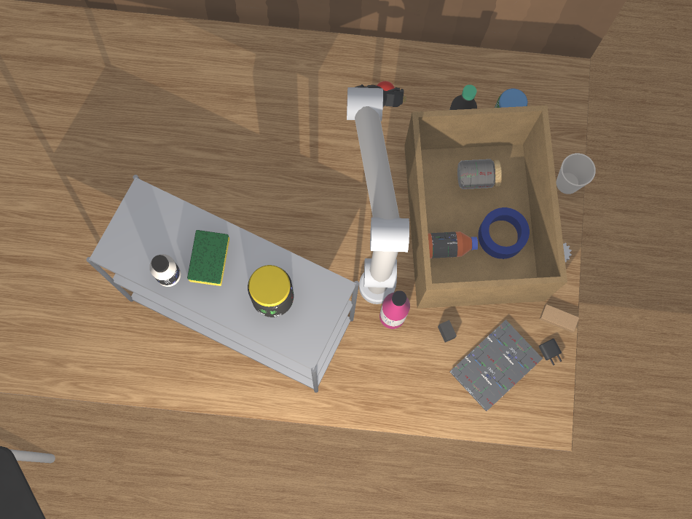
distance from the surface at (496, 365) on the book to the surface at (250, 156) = 0.76m.
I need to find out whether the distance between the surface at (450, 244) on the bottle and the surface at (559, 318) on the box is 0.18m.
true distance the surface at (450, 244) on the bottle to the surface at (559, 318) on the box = 0.3m.
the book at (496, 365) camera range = 2.22m.
